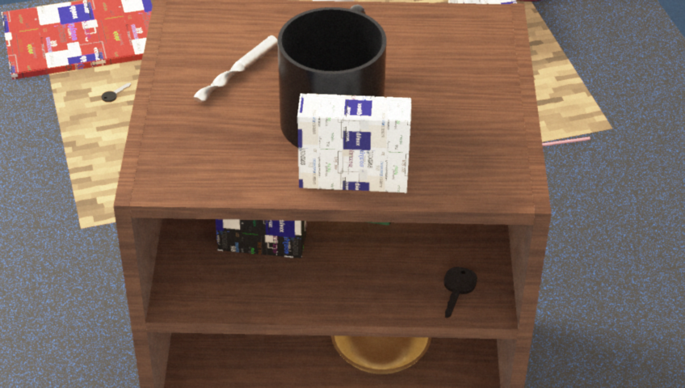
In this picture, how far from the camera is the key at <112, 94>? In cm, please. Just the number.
177.5
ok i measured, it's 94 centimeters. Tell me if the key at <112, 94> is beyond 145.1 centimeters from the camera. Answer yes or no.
No
